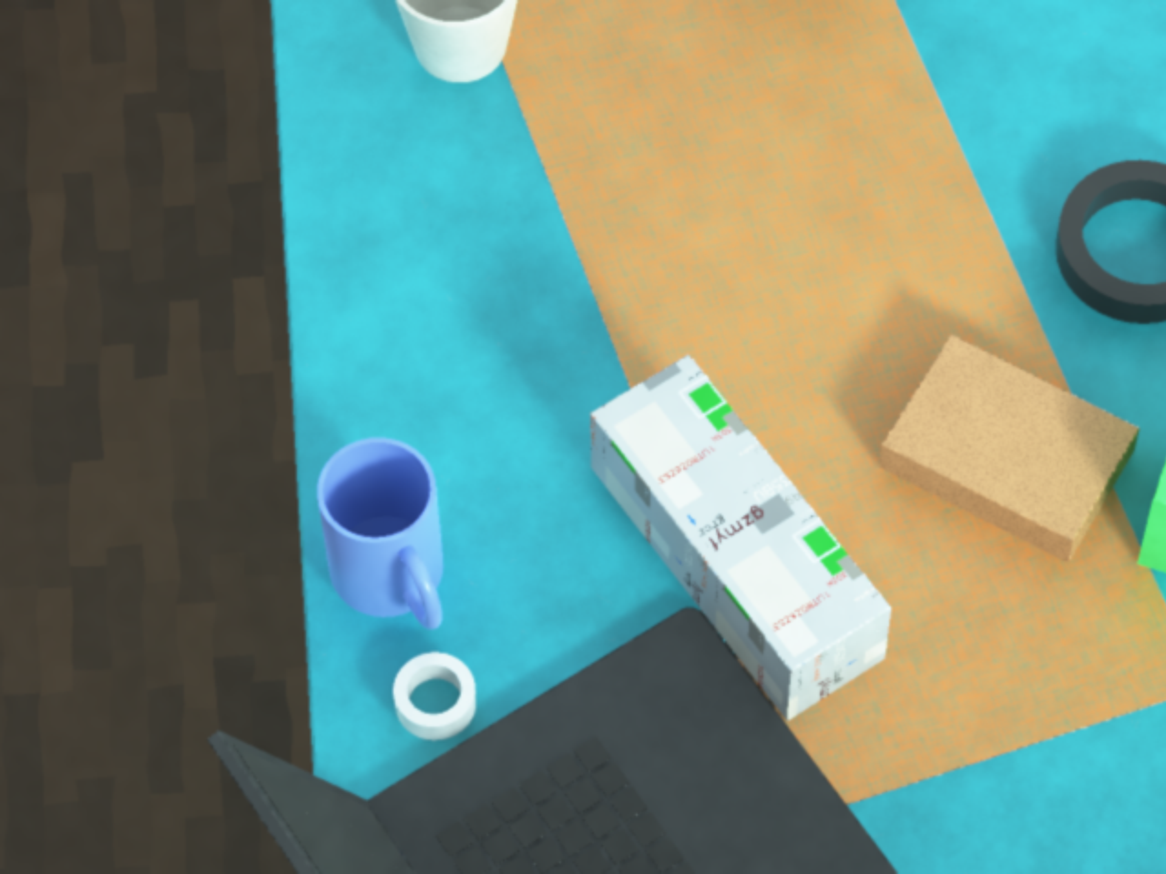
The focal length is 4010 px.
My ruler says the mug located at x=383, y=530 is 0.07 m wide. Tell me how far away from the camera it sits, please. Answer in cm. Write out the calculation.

Actual size = 7.0 cm (given)
Edges: (325, 541), (440, 530)
Apparent size = sqrt((440 - 325)^2 + (541 - 530)^2) = 116 px
Depth = focal length * actual size / apparent size = 4010 * 7.0 / 116 = 242.0 cm
